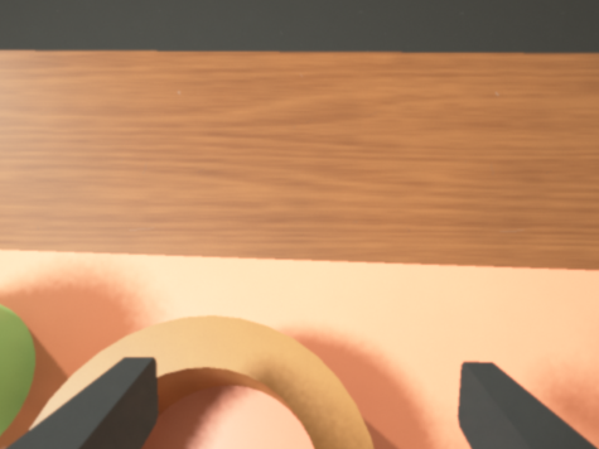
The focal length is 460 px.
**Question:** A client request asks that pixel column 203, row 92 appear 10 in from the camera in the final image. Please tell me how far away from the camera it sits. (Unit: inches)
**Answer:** ~10.3 in

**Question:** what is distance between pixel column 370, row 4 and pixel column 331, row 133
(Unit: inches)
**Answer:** ~53 in

